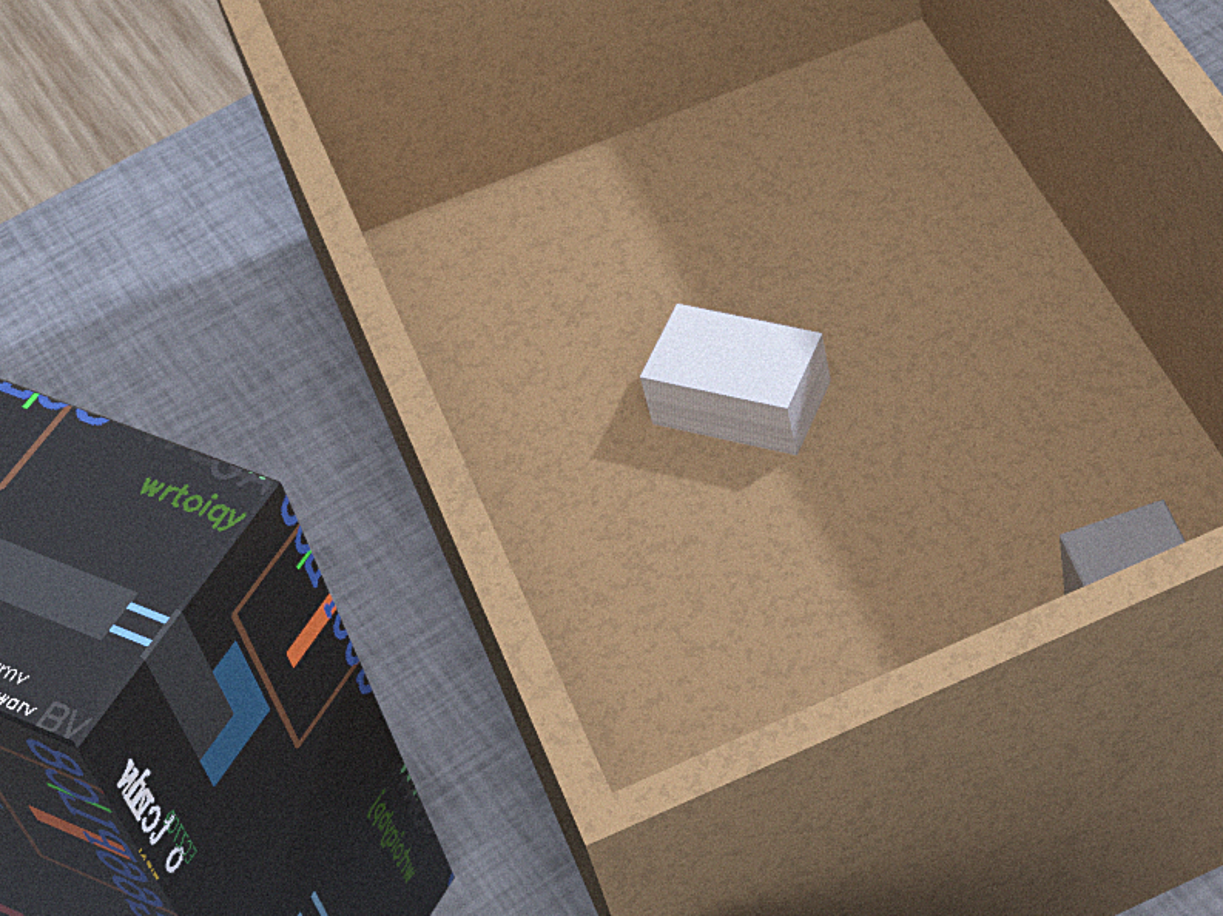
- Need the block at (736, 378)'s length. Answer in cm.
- Approx. 4.6 cm
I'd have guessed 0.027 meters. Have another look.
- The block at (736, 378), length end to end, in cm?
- Approx. 4.6 cm
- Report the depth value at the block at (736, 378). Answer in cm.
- Approx. 73 cm
